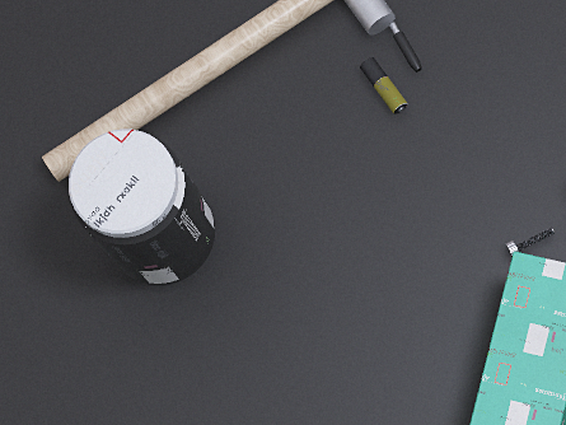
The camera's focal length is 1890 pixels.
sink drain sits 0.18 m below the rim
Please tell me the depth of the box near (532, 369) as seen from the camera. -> 1.38 m from the camera.
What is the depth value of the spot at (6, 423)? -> The spot at (6, 423) sits about 1.52 m away.
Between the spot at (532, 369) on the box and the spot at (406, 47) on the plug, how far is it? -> Around 0.31 m.
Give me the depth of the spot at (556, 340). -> It's roughly 1.39 m from the lens.
